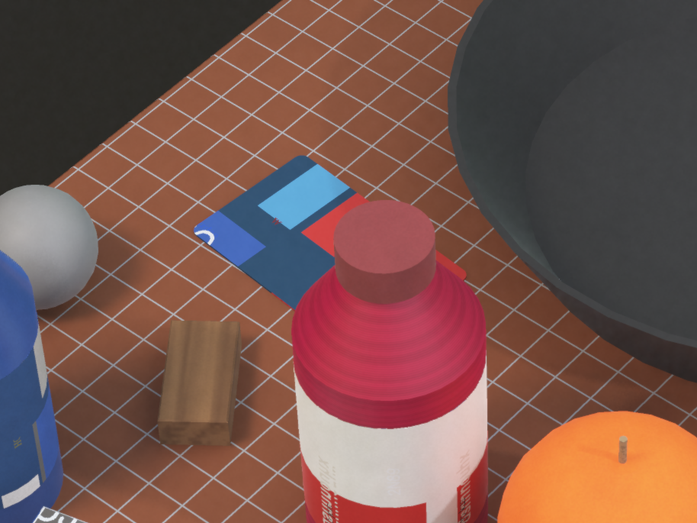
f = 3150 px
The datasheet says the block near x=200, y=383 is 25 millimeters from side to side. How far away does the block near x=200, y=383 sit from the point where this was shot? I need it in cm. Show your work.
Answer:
Actual span ~ 2.5 cm (from the question)
Opposite edges: (163, 378), (236, 387)
Apparent span = sqrt((236 - 163)**2 + (387 - 378)**2) = 74 px
Distance from the camera = focal length * actual span / apparent span = 3150 * 2.5 / 74 = 106.4 cm
